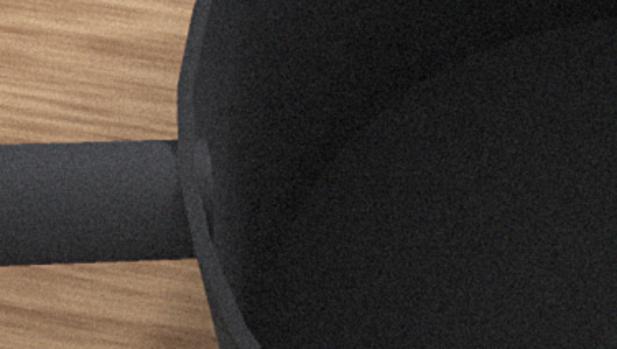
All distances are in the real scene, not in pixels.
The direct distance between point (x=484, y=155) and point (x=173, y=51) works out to 8.3 cm.
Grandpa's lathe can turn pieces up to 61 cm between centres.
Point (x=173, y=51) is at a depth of 54.6 cm.
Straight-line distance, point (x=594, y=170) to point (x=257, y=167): 9 cm.
